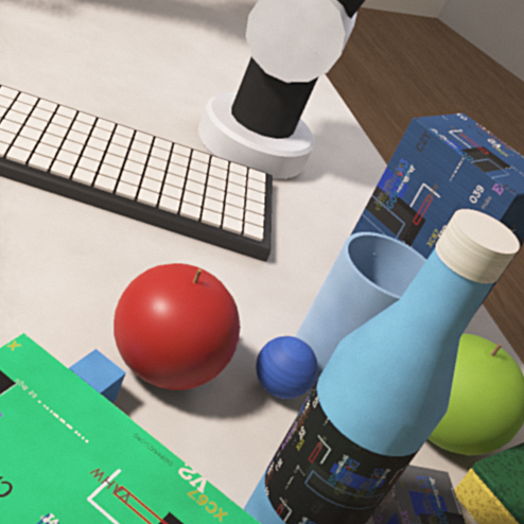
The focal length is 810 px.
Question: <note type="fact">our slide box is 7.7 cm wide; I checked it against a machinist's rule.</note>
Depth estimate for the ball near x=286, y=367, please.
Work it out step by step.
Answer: Actual size ~ 4.1 cm
Opposite edges: (256, 367), (317, 367)
Size in pixels = 317 - 256 = 61 px
Depth = focal length * actual size / size in pixels = 810 * 4.1 / 61 = 54.4 cm
